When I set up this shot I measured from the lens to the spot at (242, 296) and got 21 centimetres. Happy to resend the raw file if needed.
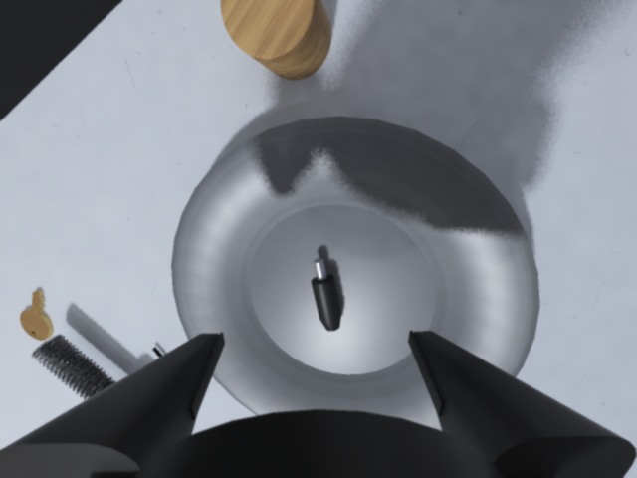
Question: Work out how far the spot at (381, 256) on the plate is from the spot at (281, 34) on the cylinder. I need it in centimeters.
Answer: Approximately 12.7 centimetres

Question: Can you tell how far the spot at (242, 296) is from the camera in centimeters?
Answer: 21 centimetres

